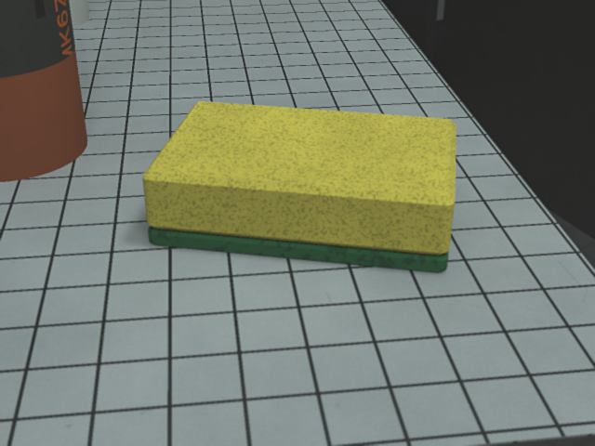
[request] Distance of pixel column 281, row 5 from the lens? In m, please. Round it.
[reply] about 0.51 metres
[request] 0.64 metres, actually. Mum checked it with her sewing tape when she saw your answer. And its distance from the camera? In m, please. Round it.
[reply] 0.64 metres
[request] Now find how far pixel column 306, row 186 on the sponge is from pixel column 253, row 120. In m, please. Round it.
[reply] about 0.07 metres
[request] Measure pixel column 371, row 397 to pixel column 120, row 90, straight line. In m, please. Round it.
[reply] about 0.29 metres
